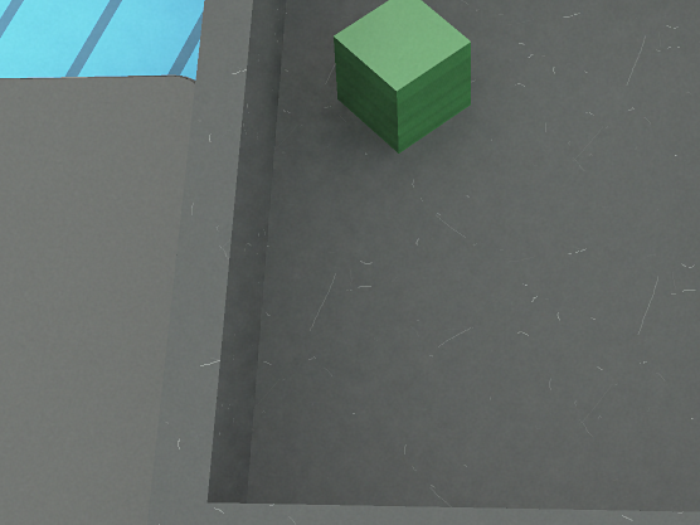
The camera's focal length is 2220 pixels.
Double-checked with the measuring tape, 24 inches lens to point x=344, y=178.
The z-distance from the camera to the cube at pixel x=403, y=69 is 23.5 inches.
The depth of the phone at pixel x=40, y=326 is 22.7 inches.
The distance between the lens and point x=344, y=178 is 24 inches.
